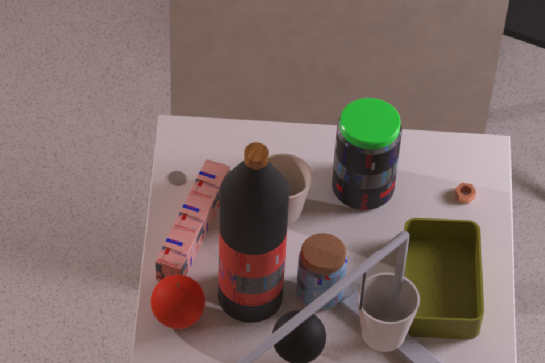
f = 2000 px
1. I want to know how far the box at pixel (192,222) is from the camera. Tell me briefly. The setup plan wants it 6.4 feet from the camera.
Somewhere near 8.9 feet.
